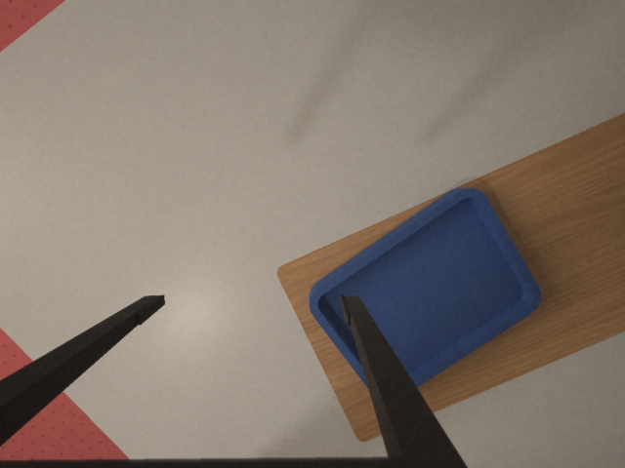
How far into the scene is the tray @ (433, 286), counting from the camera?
about 29.9 centimeters

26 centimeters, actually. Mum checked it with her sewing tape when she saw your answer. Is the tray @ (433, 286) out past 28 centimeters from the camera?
no

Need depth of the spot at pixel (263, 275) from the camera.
about 25.4 centimeters

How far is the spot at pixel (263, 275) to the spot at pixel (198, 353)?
about 8.7 centimeters

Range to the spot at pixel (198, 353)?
about 26.3 centimeters

